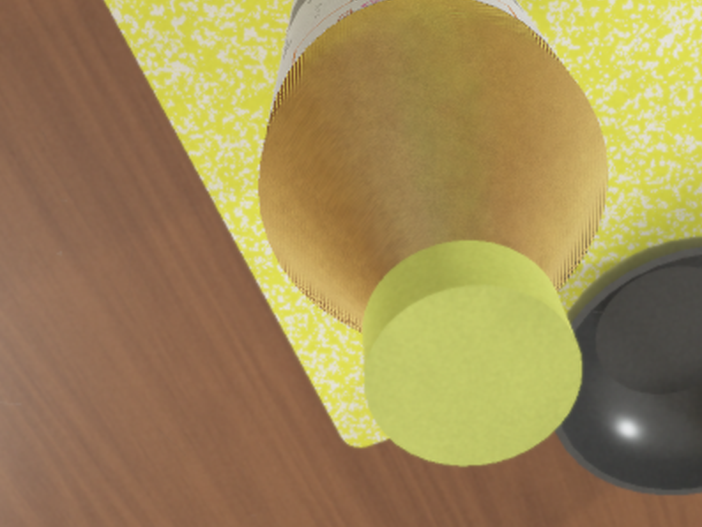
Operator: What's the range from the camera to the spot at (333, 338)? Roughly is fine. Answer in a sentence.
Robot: The distance between the lens and the spot at (333, 338) is 37 cm.
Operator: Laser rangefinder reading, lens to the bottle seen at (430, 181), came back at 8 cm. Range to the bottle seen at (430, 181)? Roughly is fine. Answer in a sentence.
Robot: Measured from the camera, the bottle seen at (430, 181) is 8 cm away.
